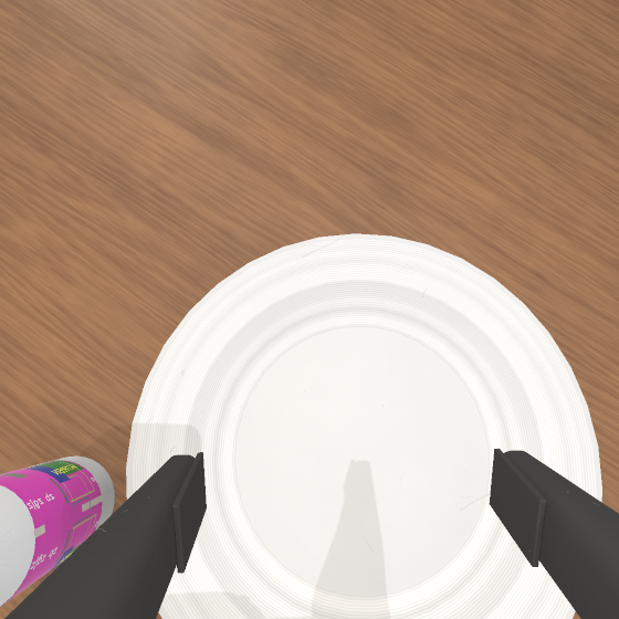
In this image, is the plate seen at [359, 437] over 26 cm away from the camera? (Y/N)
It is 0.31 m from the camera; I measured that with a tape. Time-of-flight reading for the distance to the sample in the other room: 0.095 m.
Y
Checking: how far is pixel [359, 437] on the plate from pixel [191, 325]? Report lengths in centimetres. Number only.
15.5
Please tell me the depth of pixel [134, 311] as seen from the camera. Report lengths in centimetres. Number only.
32.9
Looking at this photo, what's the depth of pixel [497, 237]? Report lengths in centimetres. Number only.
35.8
